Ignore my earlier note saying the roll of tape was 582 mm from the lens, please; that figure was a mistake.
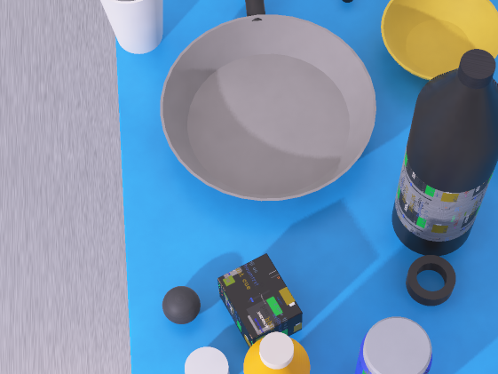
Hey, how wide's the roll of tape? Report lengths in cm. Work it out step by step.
Distance ≈ 114.7 cm
Edge pixels: (407, 272), (453, 287)
Size in the image = sqrt((453 - 407)^2 + (287 - 272)^2) = 48 px
Focal length ≈ 1090 px
True size = distance * size in the image / focal length = 114.7 * 48 / 1090 = 5.1 cm
